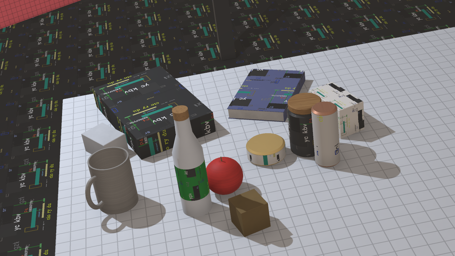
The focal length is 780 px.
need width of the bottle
0.06 m

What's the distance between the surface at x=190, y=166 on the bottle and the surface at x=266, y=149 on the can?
0.23 m

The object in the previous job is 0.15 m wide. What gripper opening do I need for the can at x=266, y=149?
0.08 m

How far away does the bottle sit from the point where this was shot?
1.48 m

